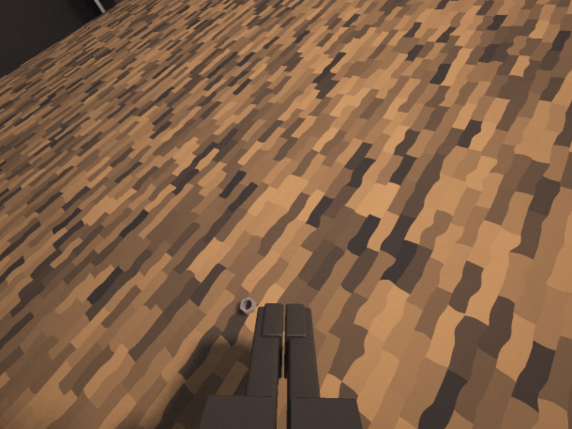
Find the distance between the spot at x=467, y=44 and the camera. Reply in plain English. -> About 307 mm.
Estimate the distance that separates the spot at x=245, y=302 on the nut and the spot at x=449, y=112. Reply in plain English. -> Around 241 mm, point to point.
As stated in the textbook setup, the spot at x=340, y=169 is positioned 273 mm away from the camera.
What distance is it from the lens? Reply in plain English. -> Using the given value, 273 mm.
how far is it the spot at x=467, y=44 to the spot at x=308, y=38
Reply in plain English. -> It comes to 213 mm.
